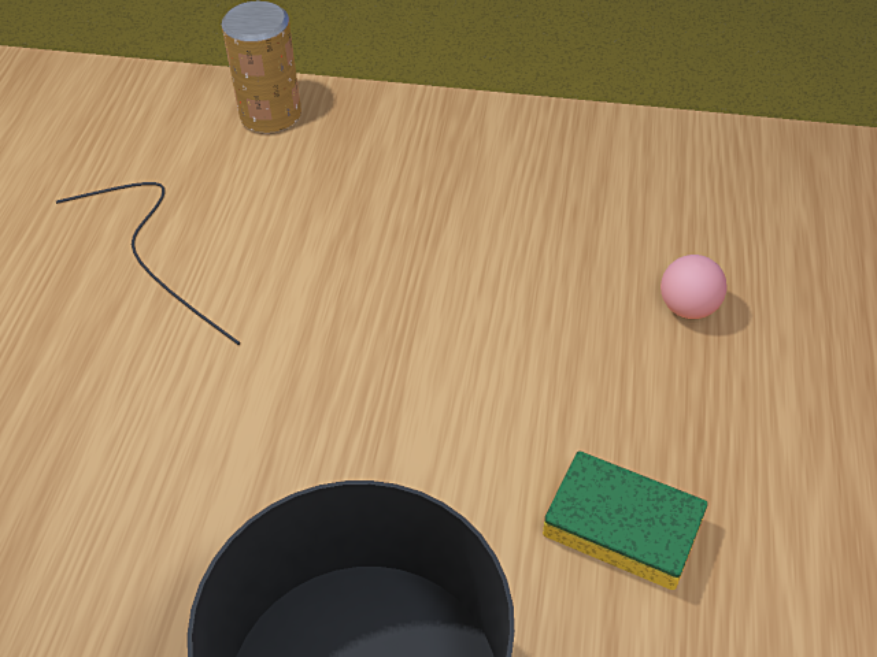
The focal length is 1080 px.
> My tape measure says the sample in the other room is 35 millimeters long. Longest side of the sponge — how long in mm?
105
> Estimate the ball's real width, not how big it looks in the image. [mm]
54
